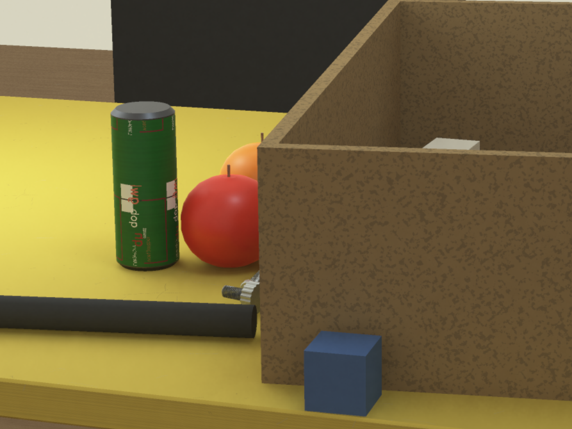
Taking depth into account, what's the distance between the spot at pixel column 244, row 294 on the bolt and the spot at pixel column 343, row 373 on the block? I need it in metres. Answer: Approx. 0.2 meters.
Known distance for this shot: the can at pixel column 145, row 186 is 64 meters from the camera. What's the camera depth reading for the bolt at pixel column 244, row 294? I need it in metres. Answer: Approx. 1.6 meters.
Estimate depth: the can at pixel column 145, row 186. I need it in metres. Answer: Roughly 1.7 meters. The 64 meters figure must have the wrong number or unit.
